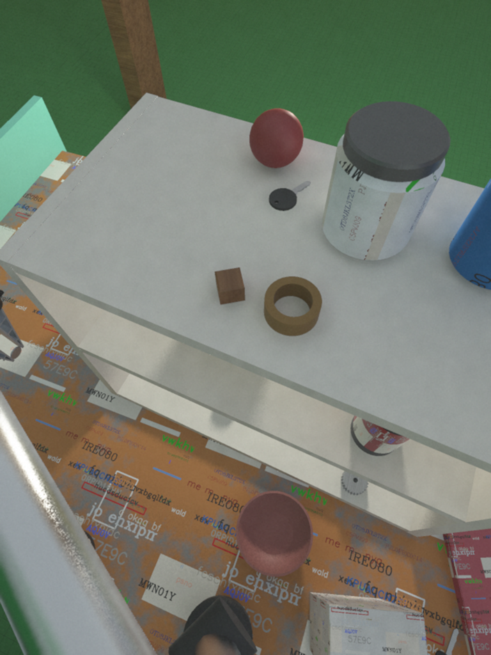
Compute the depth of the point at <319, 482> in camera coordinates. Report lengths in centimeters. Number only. 62.6
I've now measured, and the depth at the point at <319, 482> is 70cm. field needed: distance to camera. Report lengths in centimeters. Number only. 70
